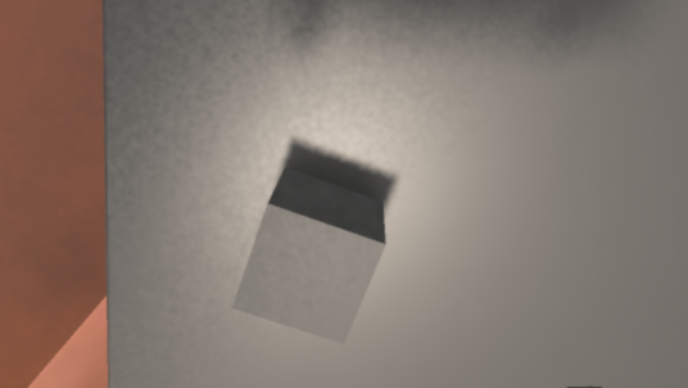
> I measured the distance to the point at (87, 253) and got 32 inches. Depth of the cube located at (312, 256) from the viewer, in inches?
6.1 inches
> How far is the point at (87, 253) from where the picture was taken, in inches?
32 inches
